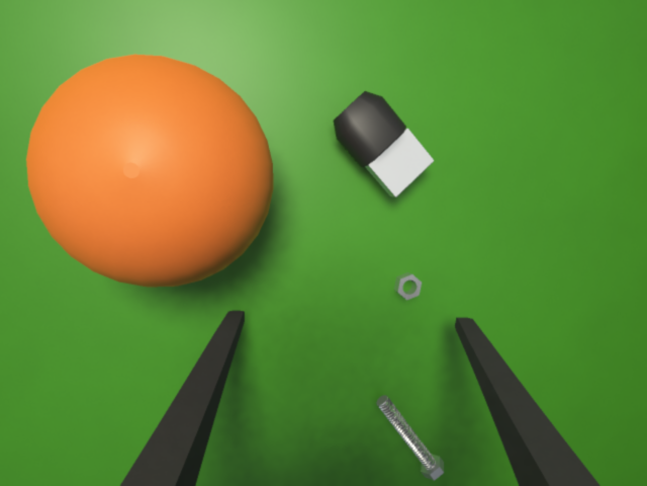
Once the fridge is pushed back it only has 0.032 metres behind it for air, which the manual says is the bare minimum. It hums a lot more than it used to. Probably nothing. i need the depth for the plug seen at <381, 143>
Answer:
0.154 metres
